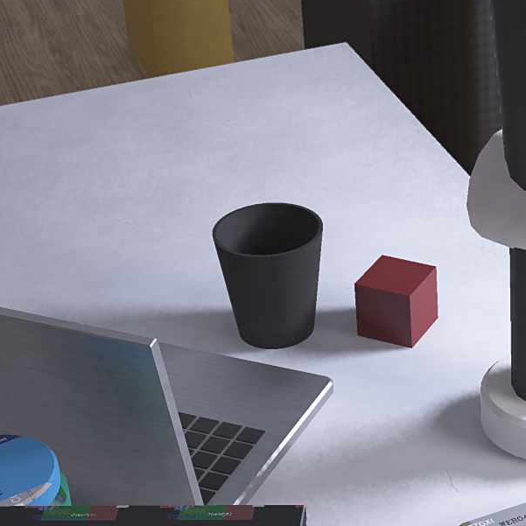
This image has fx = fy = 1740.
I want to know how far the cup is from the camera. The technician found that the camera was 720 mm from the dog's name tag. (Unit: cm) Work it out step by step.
Actual span ~ 11.8 cm
Edges: (267, 203), (267, 348)
Apparent span = 348 - 203 = 145 px
Distance from the camera = focal length * actual span / apparent span = 1740 * 11.8 / 145 = 141.6 cm
